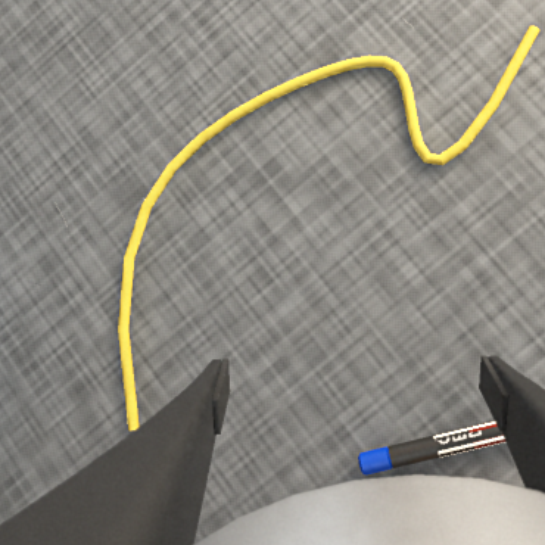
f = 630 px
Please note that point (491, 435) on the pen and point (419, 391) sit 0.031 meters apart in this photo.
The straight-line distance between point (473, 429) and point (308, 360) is 0.069 meters.
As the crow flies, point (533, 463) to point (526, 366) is 0.134 meters.
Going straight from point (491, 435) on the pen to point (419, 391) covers 0.031 meters.
